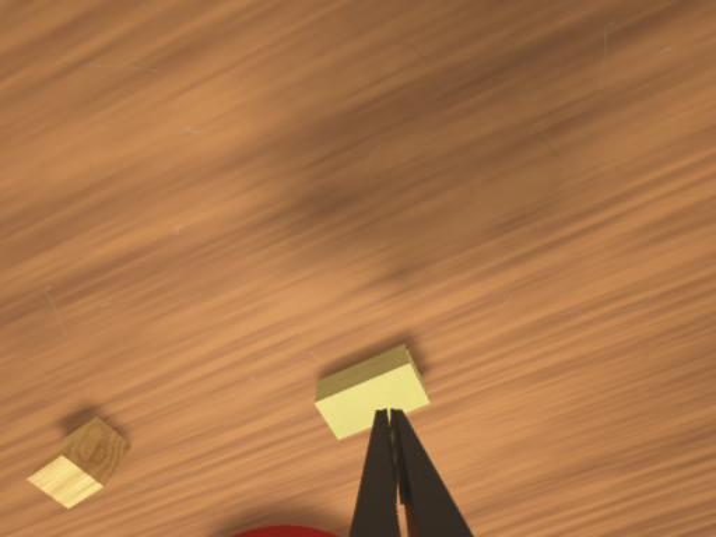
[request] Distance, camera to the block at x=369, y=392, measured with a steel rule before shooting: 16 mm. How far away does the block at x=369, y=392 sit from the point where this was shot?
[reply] Roughly 15.7 cm. The 16 mm figure must have the wrong number or unit.
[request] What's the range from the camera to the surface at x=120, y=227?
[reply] Approximately 14.4 cm
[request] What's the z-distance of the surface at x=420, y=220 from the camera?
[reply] Approximately 14.7 cm
